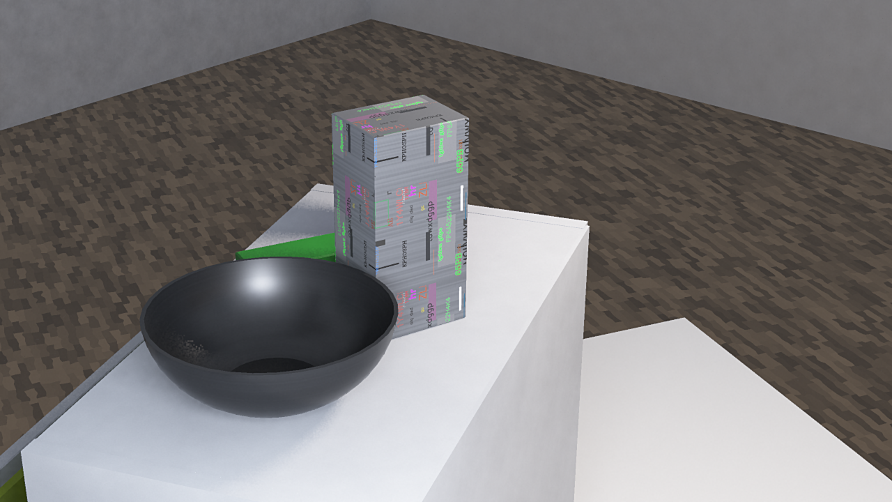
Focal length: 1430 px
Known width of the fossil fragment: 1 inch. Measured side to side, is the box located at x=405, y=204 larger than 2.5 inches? Yep.
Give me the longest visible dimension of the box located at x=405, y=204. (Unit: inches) 7 inches.
